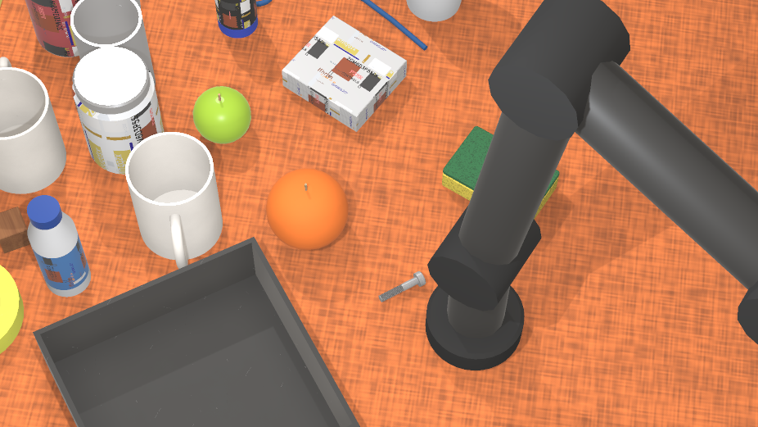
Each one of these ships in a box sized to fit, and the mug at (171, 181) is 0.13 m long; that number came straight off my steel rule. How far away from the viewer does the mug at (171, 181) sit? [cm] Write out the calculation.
Physical size = 13.0 cm (from the question)
Opposite edges: (159, 132), (192, 257)
Size in the image = √((192 - 159)² + (257 - 132)²) = 129 px
Focal length ≈ 1540 px
Depth = focal length · physical size / size in the image = 1540 · 13.0 / 129 = 155.2 cm
